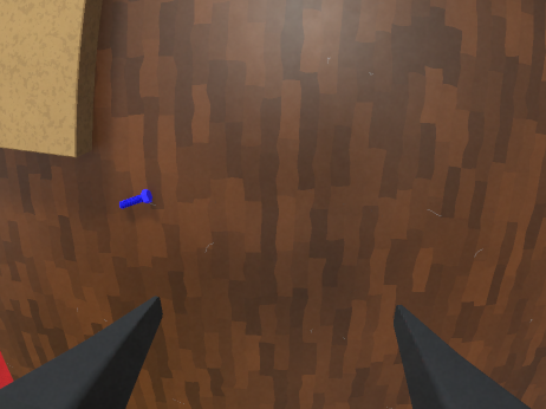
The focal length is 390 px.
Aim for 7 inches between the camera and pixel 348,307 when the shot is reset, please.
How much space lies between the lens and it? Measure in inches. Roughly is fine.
~10 inches.
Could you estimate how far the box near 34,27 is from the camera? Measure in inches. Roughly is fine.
~7 inches.
